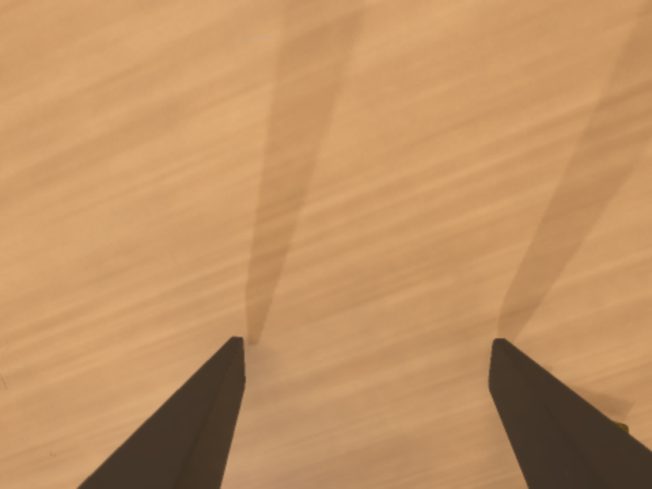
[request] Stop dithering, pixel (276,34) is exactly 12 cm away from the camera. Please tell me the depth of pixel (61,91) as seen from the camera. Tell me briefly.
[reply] Depth: 12.5 cm.
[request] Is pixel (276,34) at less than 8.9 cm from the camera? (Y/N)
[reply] N
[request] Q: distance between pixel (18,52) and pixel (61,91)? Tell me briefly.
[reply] It comes to 1.2 cm.
